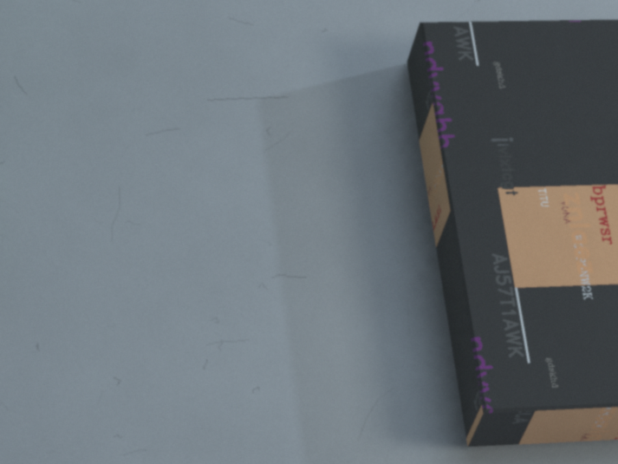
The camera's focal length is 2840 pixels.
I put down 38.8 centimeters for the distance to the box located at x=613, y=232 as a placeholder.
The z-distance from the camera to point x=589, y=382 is 73.2 centimeters.
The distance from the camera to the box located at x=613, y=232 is 75.6 centimeters.
